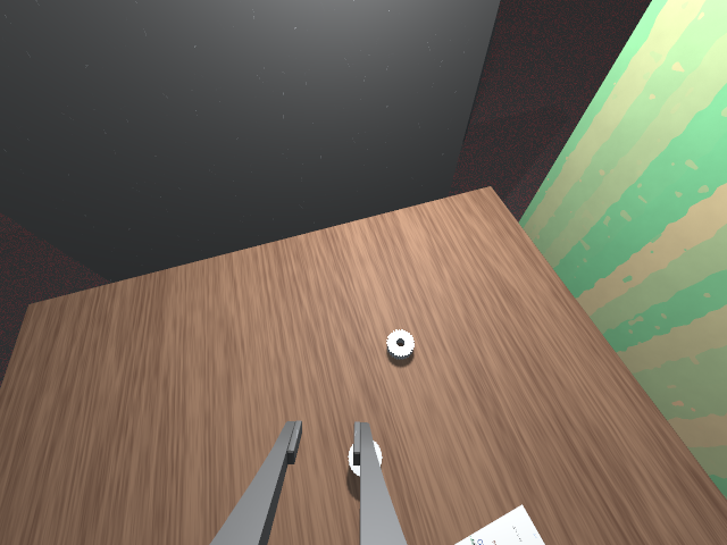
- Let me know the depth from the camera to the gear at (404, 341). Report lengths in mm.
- About 412 millimetres.
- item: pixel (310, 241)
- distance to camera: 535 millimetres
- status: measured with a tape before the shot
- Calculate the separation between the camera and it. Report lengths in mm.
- 535 millimetres.
